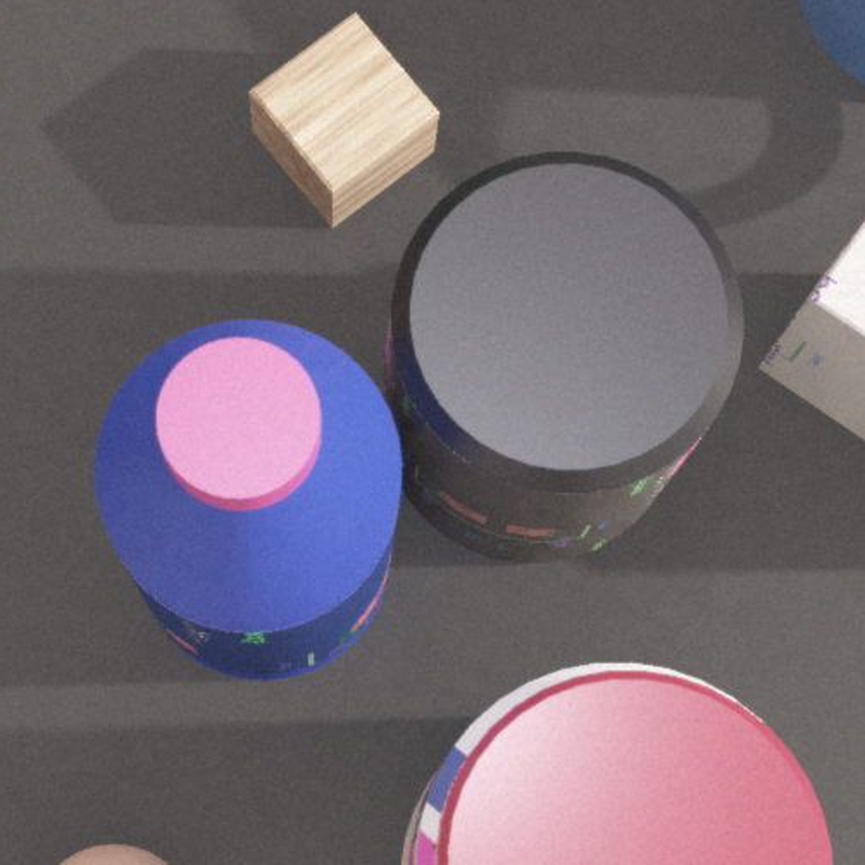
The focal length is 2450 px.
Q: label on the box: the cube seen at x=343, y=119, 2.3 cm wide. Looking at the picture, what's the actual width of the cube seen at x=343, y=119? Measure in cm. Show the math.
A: Actual span: about 2.3 cm (from the question)
Answer: 2.3 cm
